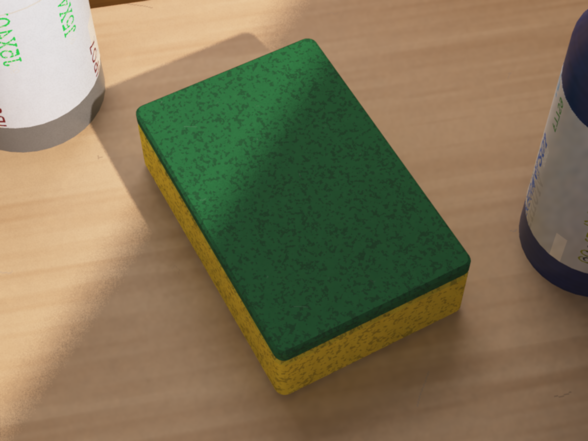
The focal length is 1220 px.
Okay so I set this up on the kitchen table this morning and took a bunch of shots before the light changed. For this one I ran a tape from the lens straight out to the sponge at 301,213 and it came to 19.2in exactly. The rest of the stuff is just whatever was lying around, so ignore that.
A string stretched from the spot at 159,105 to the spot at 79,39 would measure 1.8in.
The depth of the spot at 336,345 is 18.5in.
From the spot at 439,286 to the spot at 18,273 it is 7in.
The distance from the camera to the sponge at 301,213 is 19.2in.
